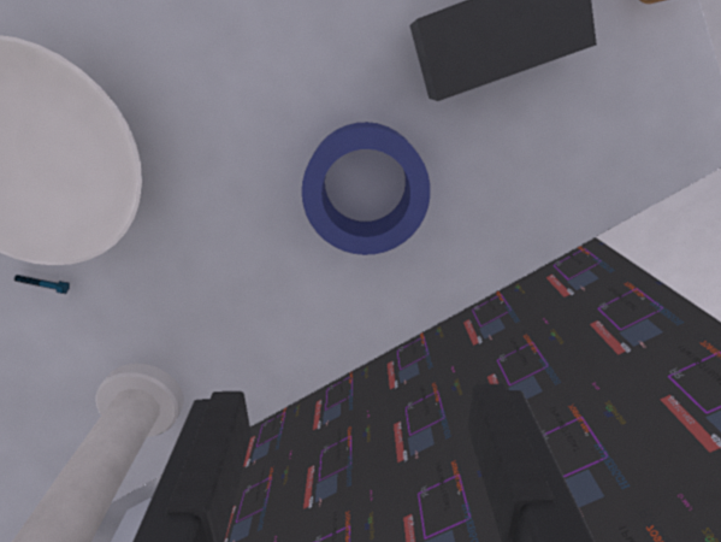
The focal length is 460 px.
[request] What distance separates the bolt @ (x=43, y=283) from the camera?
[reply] 46.1 cm
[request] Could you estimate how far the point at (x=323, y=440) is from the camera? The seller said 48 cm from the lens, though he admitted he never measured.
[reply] 103 cm
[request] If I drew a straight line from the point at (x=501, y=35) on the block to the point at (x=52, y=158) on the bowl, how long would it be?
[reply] 40 cm
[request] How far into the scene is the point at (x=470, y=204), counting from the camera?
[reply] 44.2 cm
